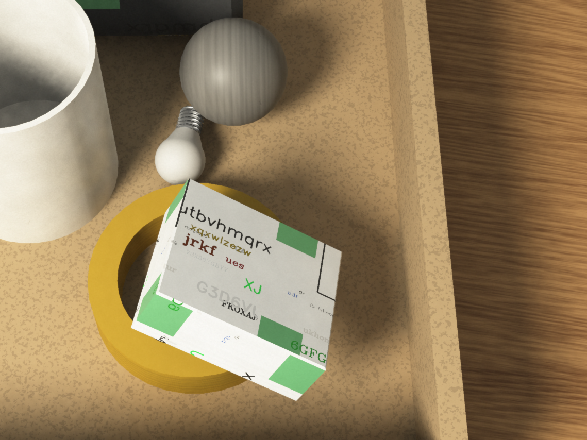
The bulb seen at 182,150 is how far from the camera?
About 62.8 cm.

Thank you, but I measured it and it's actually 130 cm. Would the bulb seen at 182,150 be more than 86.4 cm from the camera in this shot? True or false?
true

